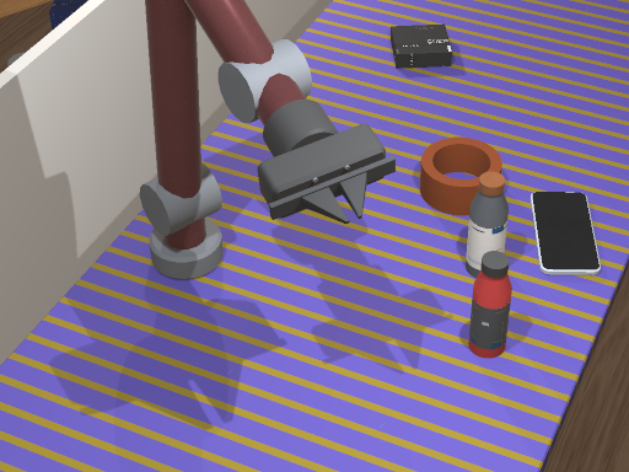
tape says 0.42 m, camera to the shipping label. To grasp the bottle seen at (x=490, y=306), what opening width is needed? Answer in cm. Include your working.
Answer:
Depth ≈ 137.9 cm
Edges: (471, 302), (509, 306)
Span in the image = √((509 - 471)² + (306 - 302)²) = 38 px
Focal length ≈ 1240 px
True span = depth · span in the image / focal length = 137.9 · 38 / 1240 = 4.2 cm
